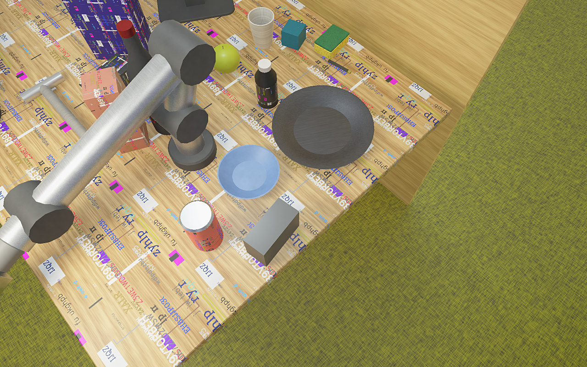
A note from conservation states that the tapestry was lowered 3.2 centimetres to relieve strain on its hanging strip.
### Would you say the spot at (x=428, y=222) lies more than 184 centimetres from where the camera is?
nope

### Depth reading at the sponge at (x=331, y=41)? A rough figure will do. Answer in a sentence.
The camera is separated from the sponge at (x=331, y=41) by 110 centimetres.

